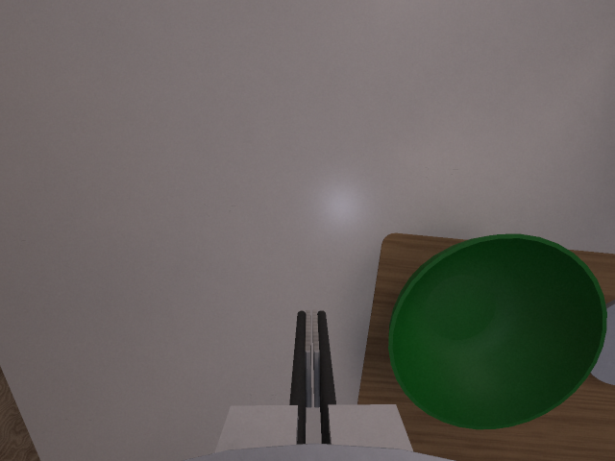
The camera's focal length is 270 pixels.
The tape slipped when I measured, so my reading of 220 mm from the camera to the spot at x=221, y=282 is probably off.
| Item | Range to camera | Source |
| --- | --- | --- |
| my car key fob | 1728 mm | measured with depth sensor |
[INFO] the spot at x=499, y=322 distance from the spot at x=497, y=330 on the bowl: 8 mm.
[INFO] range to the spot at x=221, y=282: 241 mm.
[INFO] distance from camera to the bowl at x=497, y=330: 240 mm.
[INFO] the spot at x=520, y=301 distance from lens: 230 mm.
